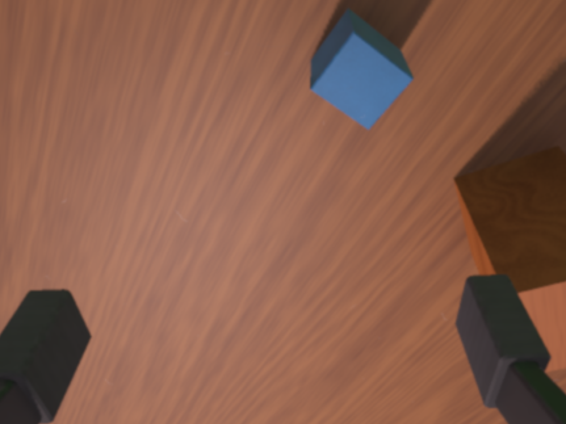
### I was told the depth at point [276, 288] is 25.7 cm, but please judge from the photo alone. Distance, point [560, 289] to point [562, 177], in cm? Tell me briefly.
Looks like 7 cm.

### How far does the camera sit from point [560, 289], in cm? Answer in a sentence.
Its depth is about 18.4 cm.

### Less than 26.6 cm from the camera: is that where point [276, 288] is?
No

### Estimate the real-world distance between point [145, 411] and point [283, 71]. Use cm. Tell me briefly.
Roughly 34.5 cm.

